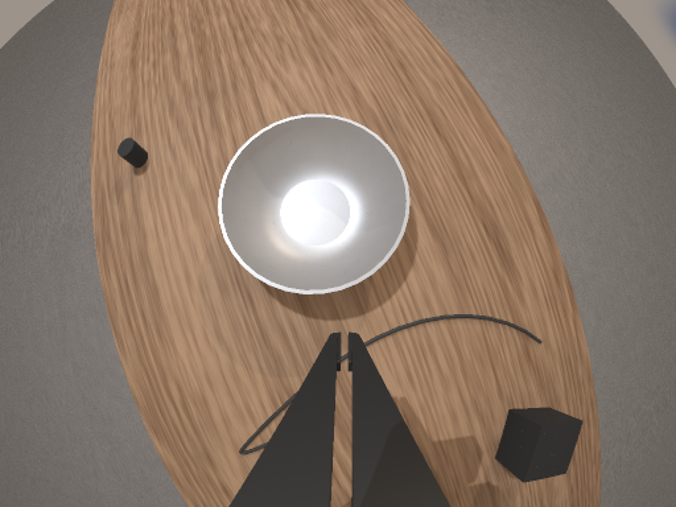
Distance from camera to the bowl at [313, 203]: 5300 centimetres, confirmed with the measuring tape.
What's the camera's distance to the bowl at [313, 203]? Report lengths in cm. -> 5300 centimetres can't be right. It looks like about 27.9 centimetres.
